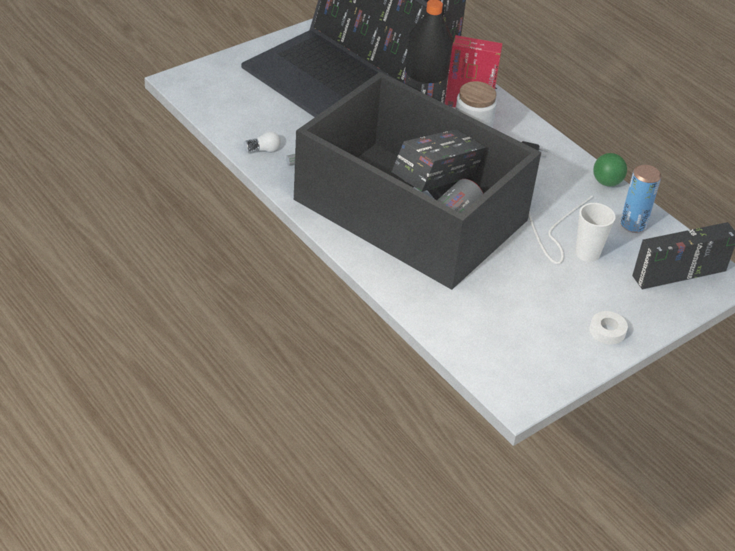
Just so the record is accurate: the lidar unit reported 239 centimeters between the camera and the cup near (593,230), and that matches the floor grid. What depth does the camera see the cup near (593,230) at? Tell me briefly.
The range from the camera to the cup near (593,230) is 239 centimeters.
